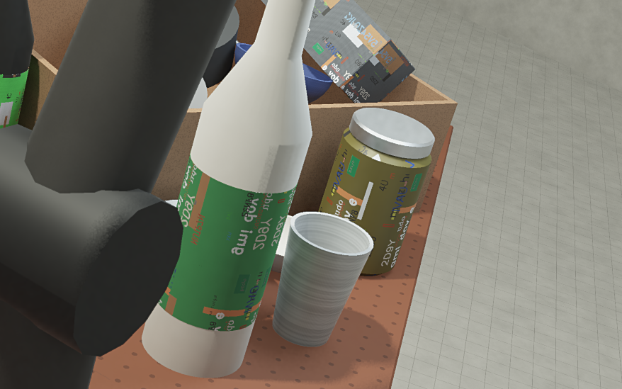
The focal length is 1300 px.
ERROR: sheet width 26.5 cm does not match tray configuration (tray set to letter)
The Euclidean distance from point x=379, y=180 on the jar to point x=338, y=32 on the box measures 21 cm.
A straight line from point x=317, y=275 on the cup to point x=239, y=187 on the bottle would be 13.6 cm long.
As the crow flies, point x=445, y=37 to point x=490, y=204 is 131.4 cm.
